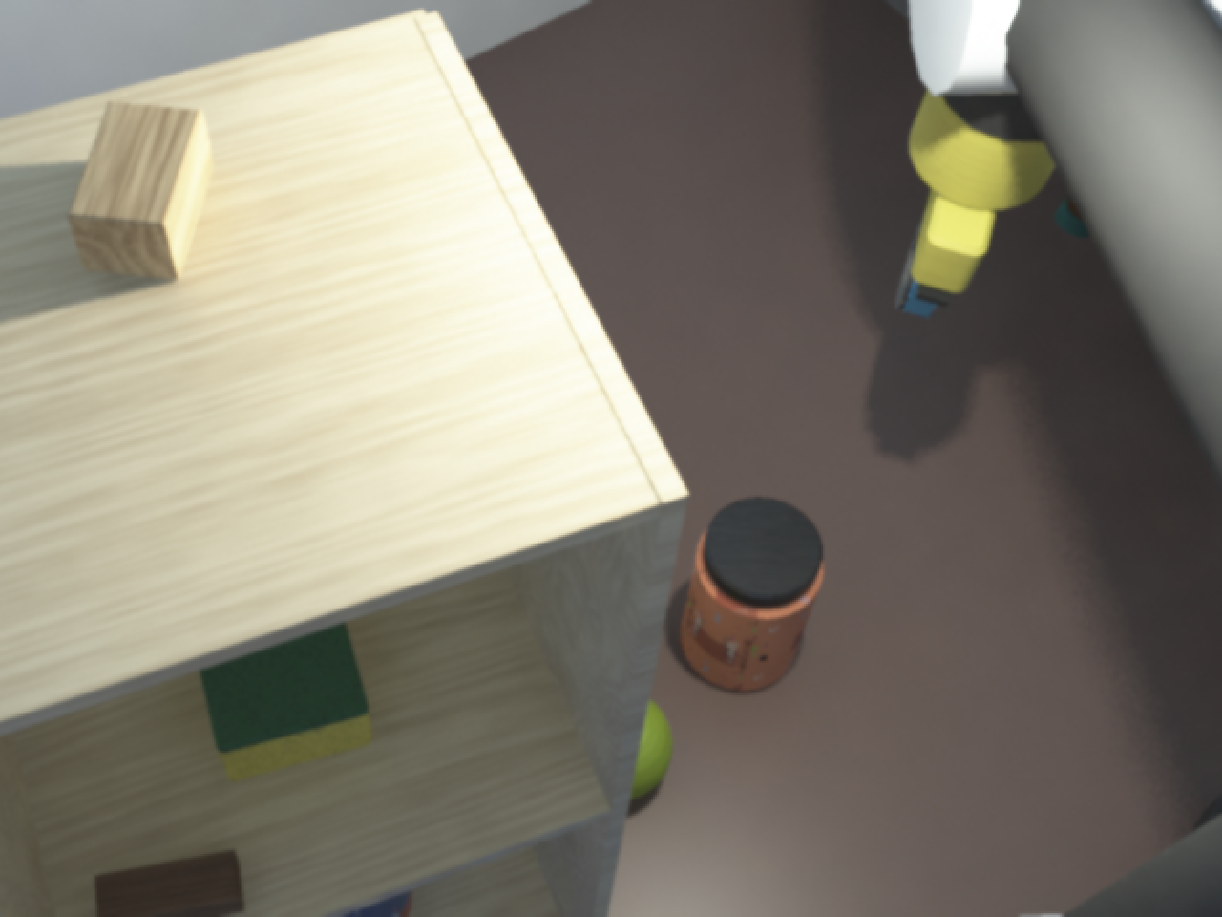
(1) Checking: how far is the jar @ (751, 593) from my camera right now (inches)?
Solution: 37 in.
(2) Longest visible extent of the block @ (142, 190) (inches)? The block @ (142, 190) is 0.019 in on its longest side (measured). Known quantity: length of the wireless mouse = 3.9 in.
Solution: I think there's been a mix-up: it looks like 2.3 in, not 0.019 in.
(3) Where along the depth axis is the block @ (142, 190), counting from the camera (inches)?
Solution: 20.9 in.
